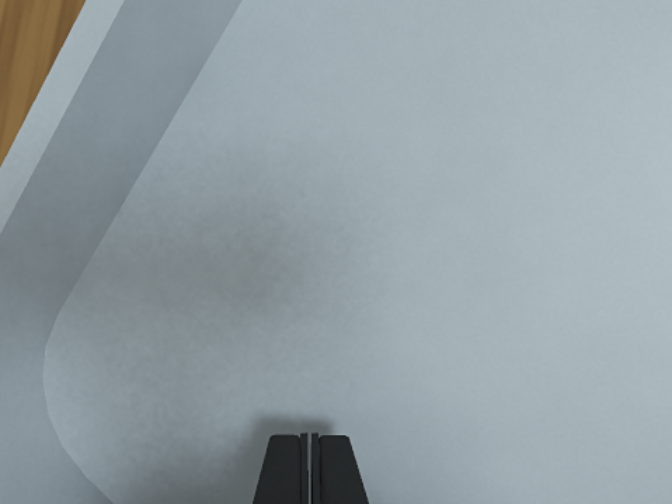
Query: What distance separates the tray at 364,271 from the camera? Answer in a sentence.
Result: The range from the camera to the tray at 364,271 is 5.6 inches.
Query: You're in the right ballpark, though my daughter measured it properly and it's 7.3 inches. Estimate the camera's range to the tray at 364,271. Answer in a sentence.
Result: The distance between the lens and the tray at 364,271 is 7.3 inches.
